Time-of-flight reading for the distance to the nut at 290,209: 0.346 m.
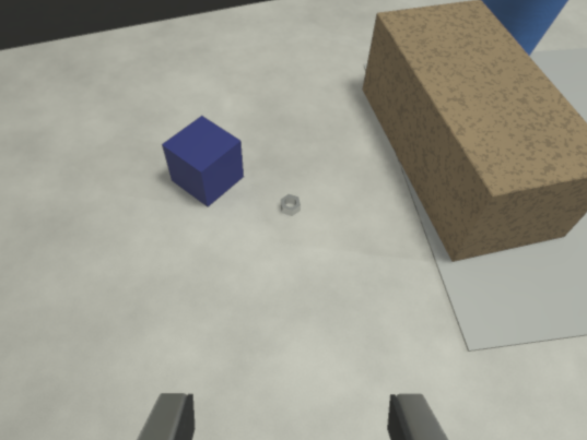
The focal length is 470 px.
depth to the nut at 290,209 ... 0.346 m
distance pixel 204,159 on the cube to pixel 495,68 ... 0.212 m
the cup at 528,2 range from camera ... 0.386 m
